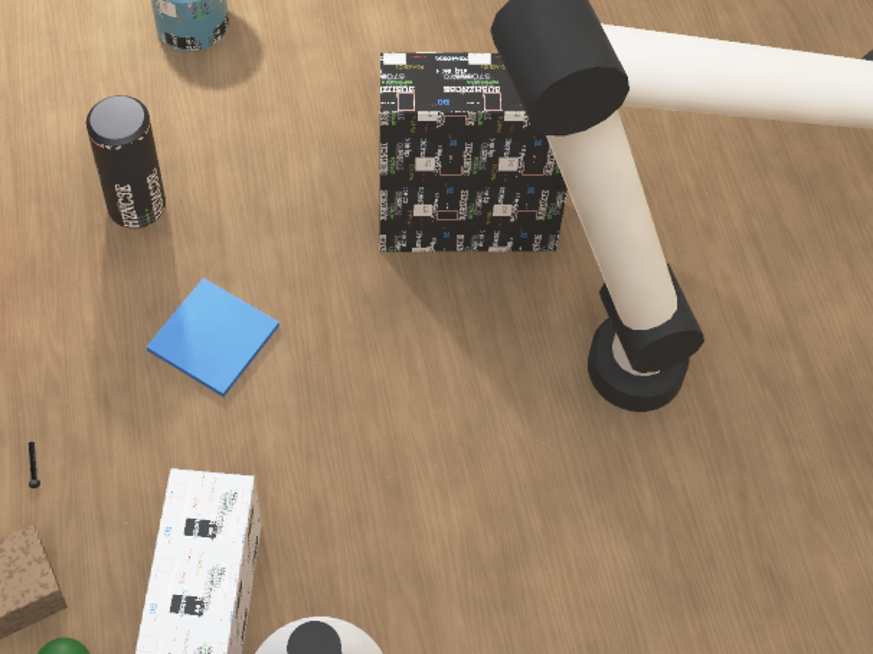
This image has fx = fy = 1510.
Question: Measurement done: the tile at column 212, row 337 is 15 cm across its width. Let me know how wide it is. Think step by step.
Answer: True span ~ 15.0 cm (as stated)
There's nothing to calculate: the width is 15.0 cm.
